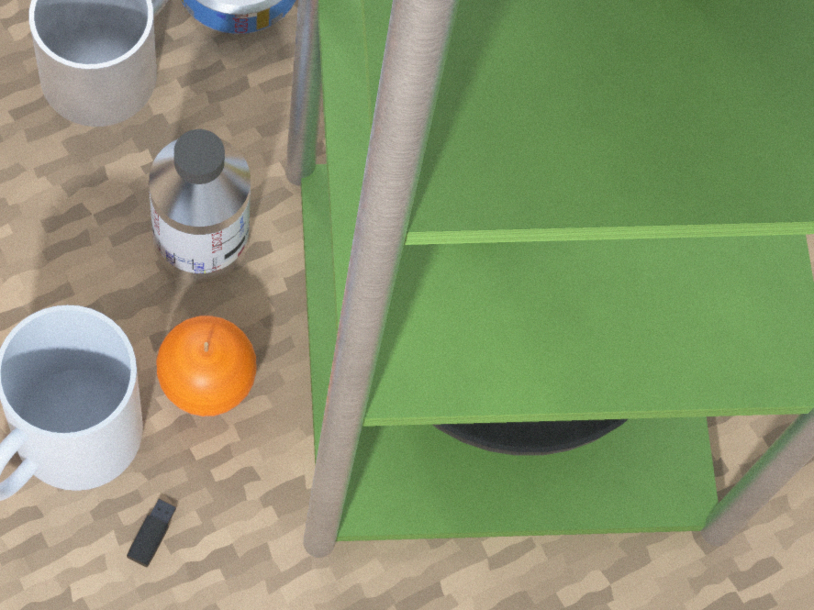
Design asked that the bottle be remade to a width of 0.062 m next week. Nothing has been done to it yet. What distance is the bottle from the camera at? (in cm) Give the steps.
Actual size ≈ 5.9 cm
Edge pixels: (150, 205), (249, 205)
Size in the image = 249 - 150 = 99 px
Focal length ≈ 1880 px
Depth = focal length · actual size / size in the image = 1880 · 5.9 / 99 = 112.0 cm
